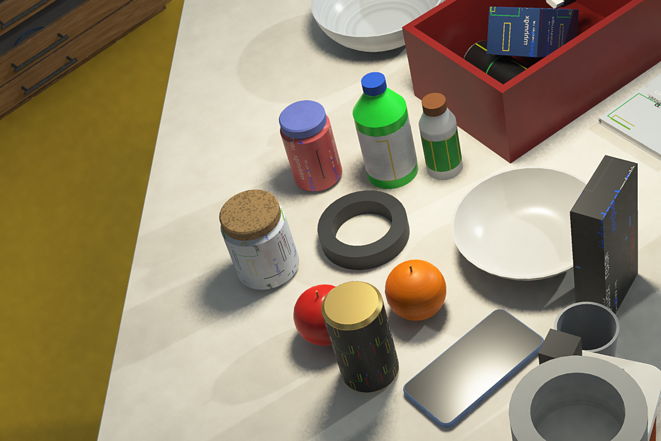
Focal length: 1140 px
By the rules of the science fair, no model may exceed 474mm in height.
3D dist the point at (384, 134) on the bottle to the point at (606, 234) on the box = 352mm
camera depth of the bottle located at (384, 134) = 1412mm
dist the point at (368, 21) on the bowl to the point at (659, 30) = 441mm
